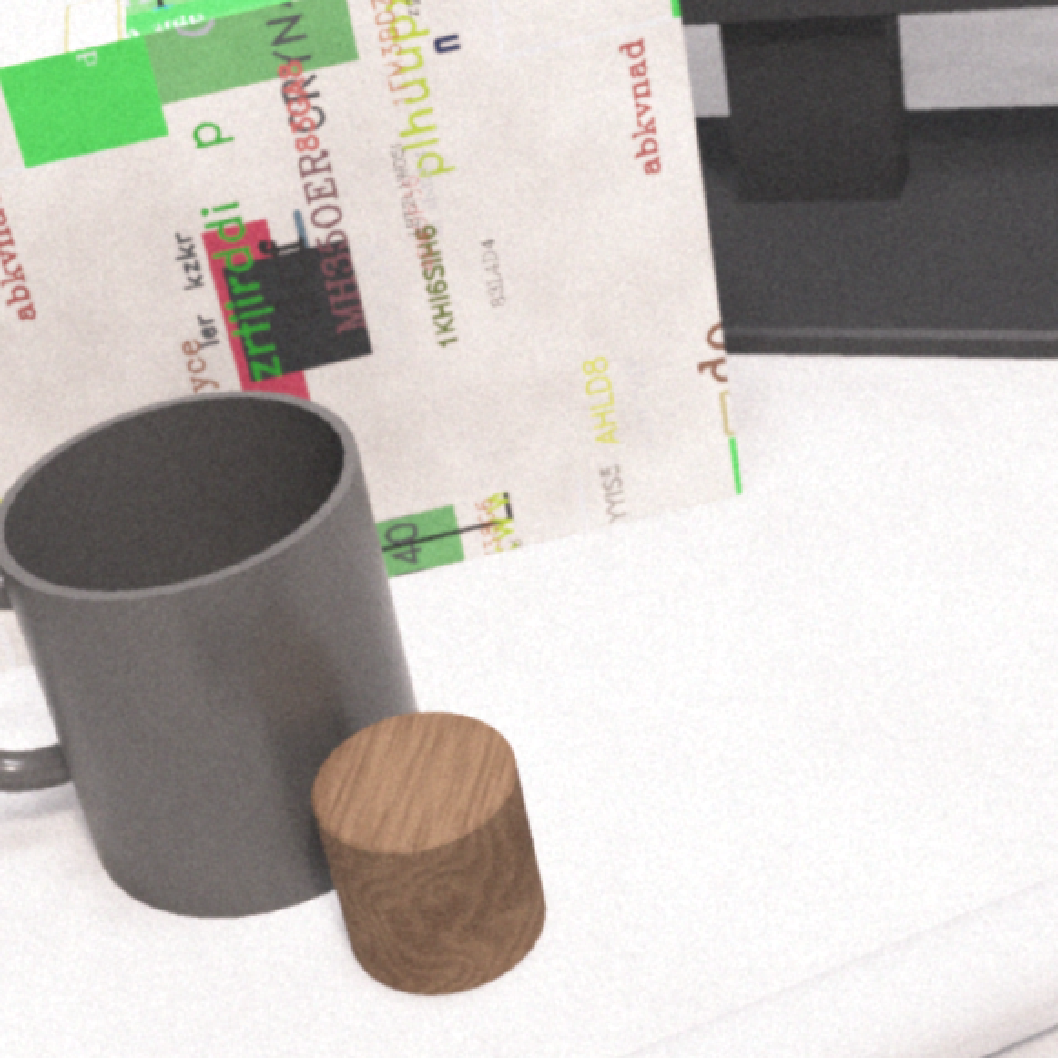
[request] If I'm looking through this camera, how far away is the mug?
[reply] I'd say 0.419 meters.
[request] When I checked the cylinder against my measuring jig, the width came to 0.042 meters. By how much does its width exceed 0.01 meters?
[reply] Going by the figure you gave, it's 0.032 meters.
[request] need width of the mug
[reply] 0.095 meters
